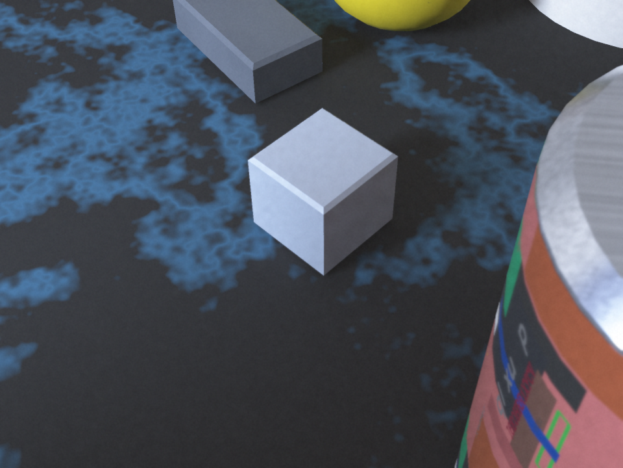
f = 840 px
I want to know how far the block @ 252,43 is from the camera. around 0.281 m
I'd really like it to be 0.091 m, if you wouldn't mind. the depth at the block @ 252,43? around 0.281 m
